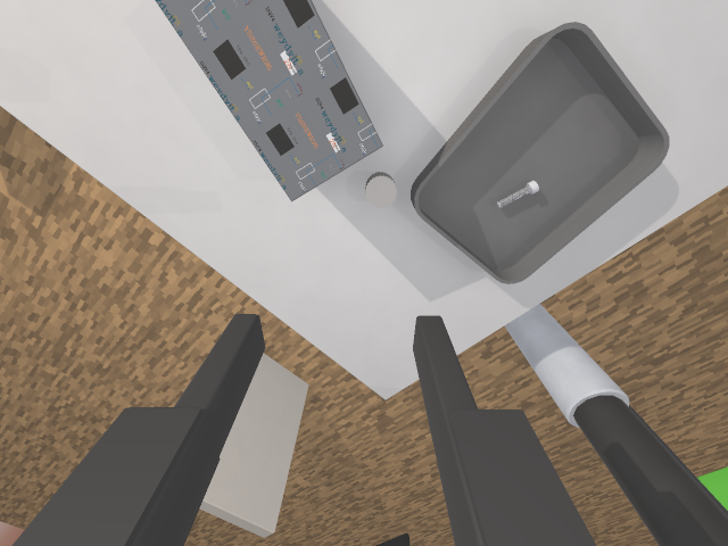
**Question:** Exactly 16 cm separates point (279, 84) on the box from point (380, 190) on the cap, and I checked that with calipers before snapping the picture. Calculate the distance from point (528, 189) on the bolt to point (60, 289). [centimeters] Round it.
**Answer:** 262 cm.

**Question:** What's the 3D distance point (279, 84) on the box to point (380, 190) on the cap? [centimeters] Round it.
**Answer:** 16 cm.

